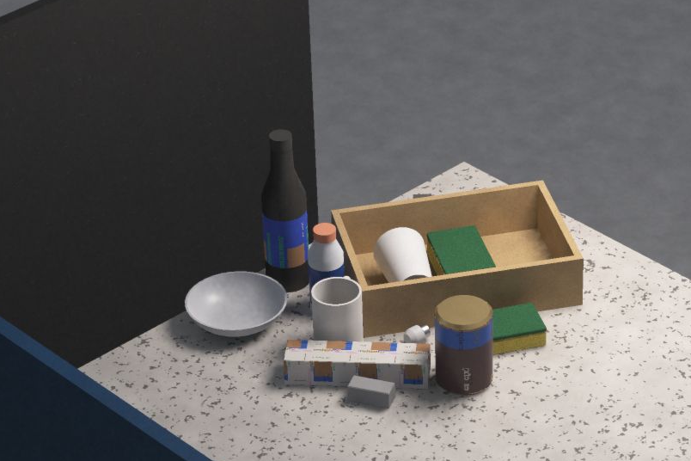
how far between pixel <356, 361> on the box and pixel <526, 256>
About 1.2 feet
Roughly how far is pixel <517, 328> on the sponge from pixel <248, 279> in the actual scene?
About 1.2 feet
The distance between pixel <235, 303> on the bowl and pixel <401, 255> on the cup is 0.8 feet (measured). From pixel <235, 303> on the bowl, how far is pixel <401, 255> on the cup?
0.8 feet
